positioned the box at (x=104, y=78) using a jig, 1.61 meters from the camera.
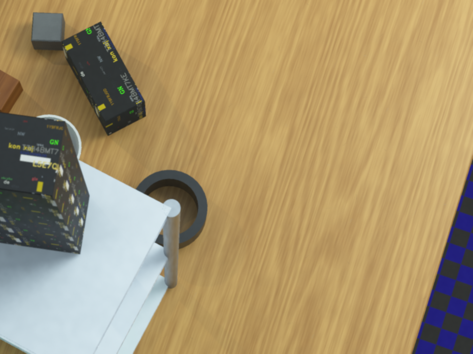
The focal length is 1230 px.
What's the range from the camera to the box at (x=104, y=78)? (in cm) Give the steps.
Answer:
Distance ≈ 161.0 cm (as stated)
There's nothing to calculate: the depth is 161.0 cm.
